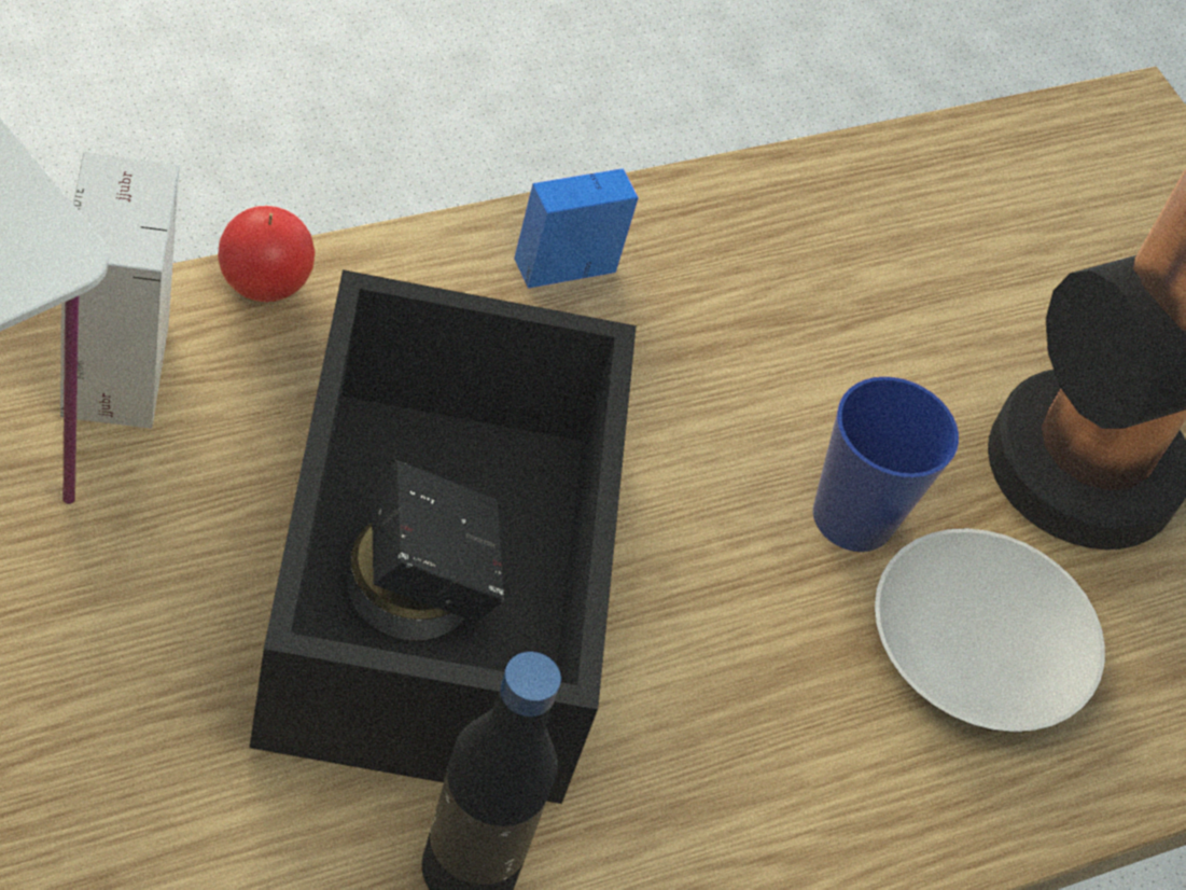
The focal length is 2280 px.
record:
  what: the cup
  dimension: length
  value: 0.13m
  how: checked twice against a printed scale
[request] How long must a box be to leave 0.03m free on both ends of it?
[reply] 0.19m
